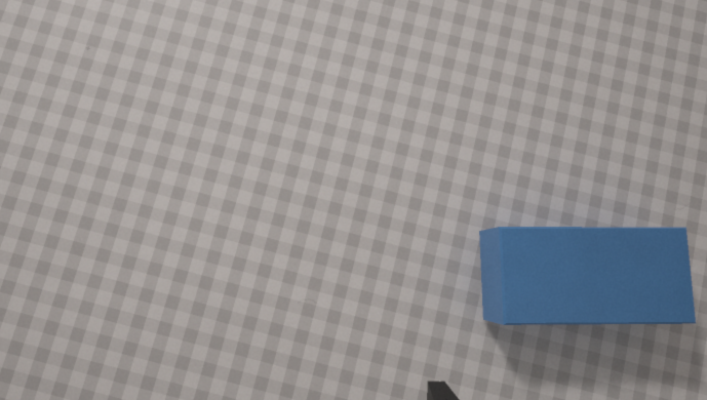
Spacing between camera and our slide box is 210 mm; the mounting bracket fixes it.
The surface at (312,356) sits 216 mm from the camera.
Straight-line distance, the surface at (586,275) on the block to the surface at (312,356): 105 mm.
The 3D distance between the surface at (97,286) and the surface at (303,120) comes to 103 mm.
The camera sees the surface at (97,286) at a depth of 211 mm.
